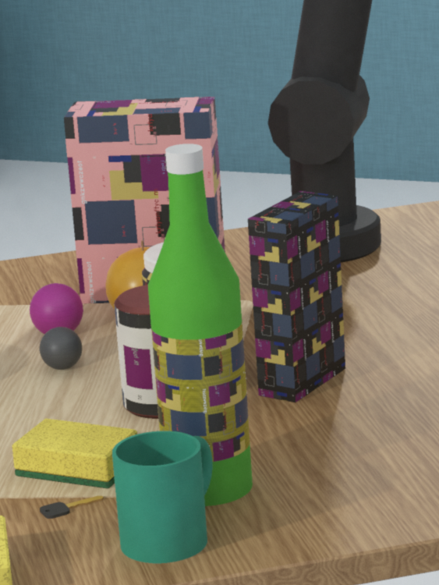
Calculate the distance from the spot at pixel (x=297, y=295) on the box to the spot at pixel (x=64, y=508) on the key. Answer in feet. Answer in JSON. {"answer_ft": 1}
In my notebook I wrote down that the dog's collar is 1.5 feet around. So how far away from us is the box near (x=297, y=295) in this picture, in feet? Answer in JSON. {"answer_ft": 6.1}
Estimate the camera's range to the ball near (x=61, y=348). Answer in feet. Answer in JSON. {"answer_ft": 6.5}
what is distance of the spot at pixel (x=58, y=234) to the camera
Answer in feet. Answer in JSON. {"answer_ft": 15.6}
